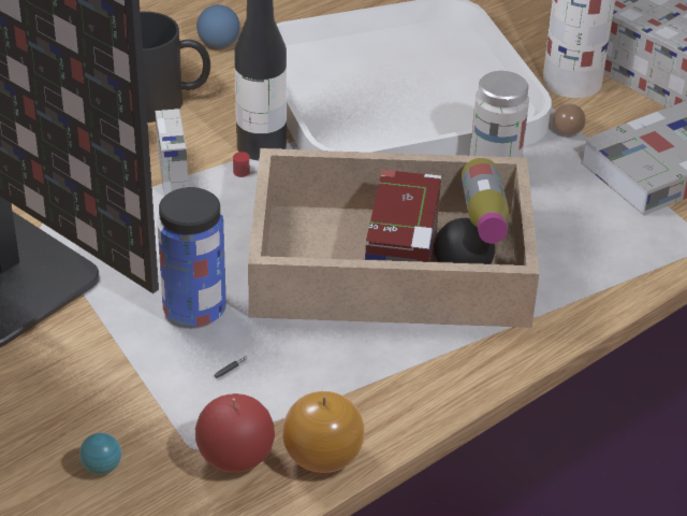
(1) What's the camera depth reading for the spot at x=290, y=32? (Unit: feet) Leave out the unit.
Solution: 6.8
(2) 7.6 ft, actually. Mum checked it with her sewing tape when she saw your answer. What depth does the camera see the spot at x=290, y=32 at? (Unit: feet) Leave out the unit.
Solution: 7.6
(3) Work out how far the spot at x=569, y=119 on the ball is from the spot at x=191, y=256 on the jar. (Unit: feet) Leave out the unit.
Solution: 2.1
